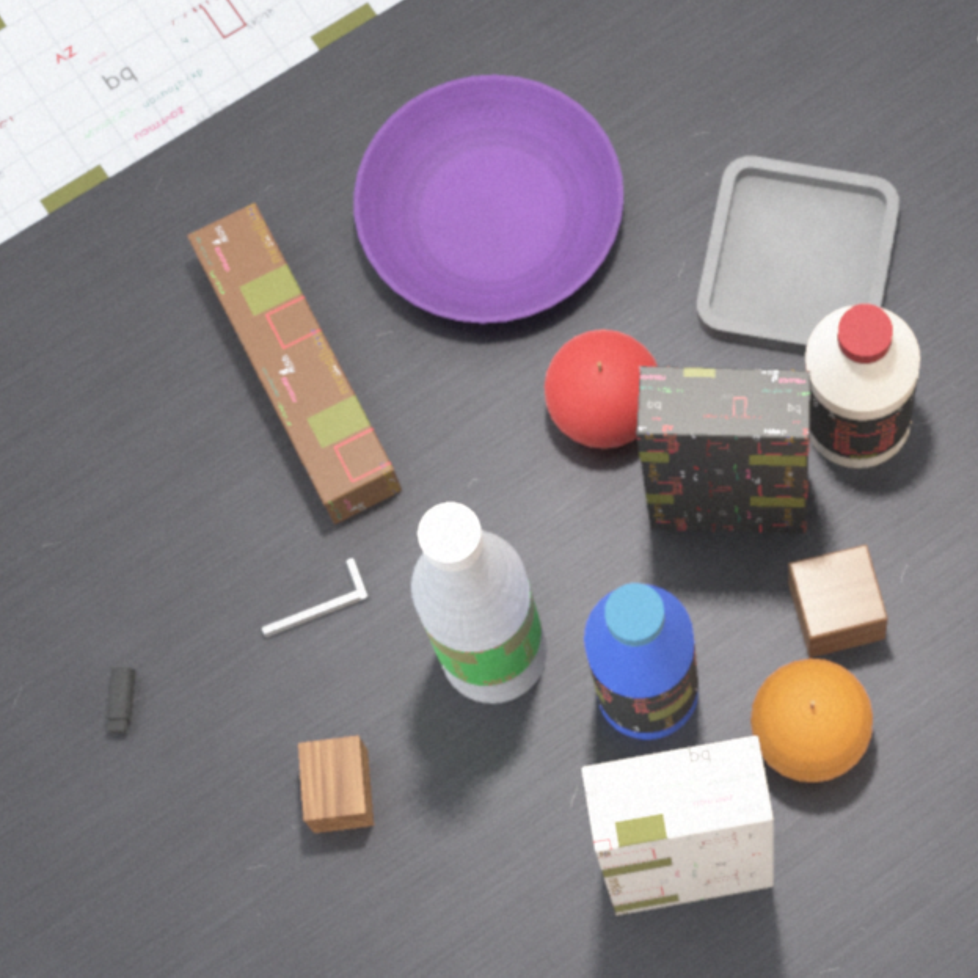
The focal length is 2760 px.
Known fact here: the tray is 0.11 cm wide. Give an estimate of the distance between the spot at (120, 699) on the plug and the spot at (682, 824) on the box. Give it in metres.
~0.38 meters
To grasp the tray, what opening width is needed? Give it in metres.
0.11 cm can't be right. It looks like about 0.11 meters.
